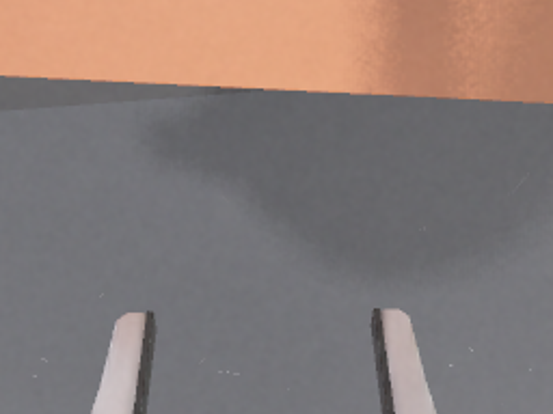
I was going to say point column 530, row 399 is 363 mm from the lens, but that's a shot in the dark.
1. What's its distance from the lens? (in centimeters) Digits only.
32.5
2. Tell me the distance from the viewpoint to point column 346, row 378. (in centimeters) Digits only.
31
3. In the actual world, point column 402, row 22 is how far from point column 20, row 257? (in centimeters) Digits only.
16.2
